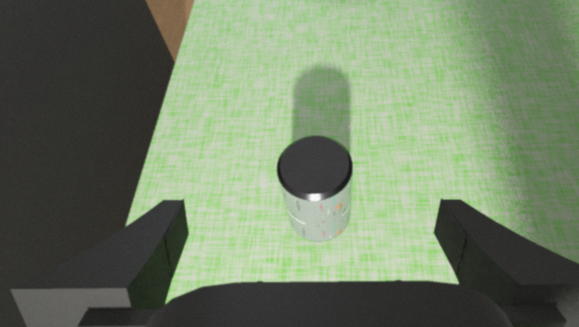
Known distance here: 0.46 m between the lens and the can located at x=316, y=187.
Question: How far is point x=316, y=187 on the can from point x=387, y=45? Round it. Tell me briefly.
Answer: Straight line: 0.45 m.

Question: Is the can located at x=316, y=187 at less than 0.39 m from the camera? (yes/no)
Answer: No

